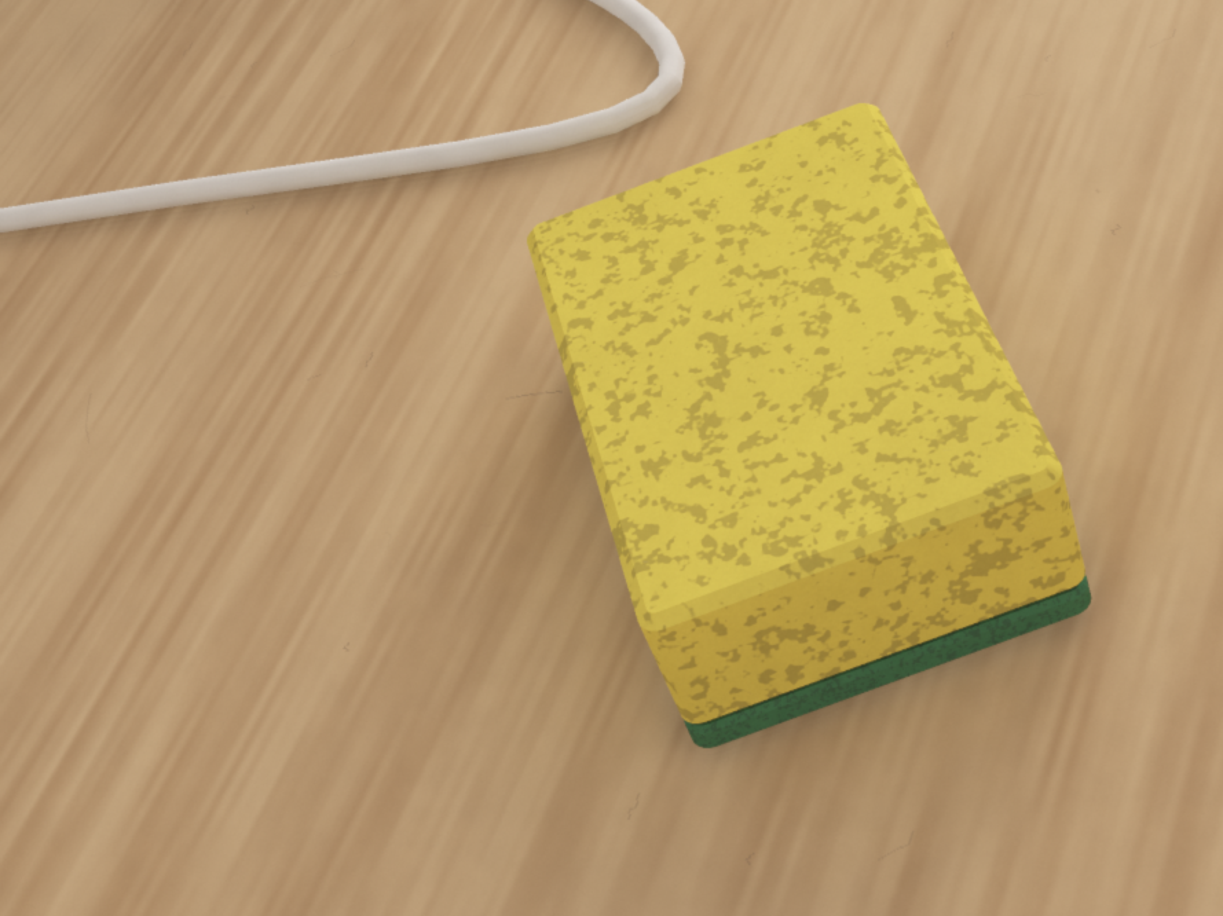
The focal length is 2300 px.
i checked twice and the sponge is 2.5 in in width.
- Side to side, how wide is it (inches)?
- 2.5 in.
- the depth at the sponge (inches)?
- 13.5 in.
